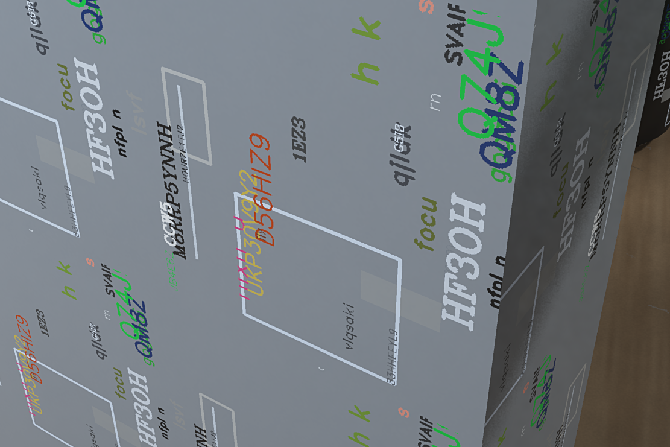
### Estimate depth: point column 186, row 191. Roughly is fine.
~7 in

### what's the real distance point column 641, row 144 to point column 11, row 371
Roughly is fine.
~12 in

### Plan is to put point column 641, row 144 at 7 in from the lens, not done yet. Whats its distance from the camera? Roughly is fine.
~18 in

